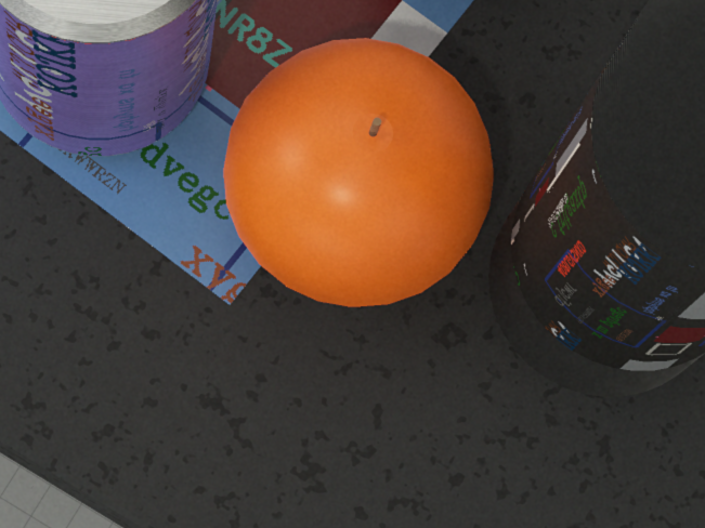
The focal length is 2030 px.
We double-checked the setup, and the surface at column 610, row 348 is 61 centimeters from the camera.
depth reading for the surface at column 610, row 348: 61 centimeters.
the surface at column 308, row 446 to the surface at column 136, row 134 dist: 11.4 centimeters.
